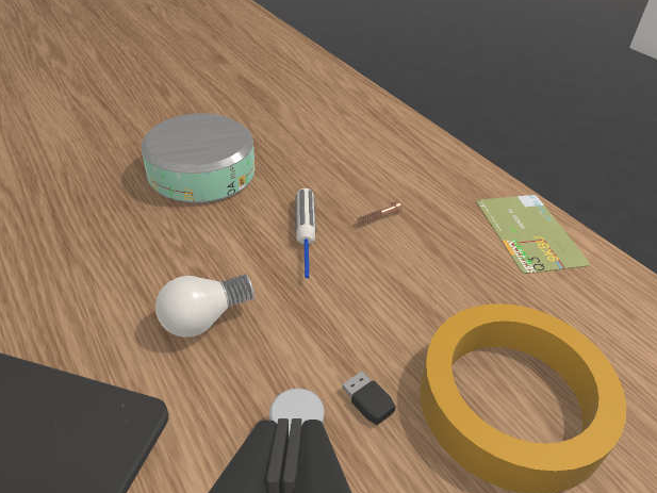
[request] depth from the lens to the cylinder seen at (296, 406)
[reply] 27.1 cm.
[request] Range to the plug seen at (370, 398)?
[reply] 29 cm.
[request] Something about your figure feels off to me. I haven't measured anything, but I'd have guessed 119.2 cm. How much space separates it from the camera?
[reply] 29 cm.
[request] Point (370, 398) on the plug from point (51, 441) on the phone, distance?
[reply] 15.7 cm.
